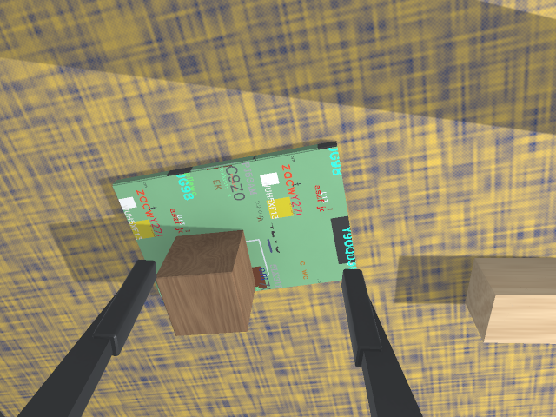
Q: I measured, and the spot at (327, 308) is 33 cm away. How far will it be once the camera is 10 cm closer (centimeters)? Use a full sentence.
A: That comes to 23 cm.
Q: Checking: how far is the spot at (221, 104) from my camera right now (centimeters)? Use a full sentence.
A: Relative to the camera, the spot at (221, 104) sits at a depth of 25.8 cm.
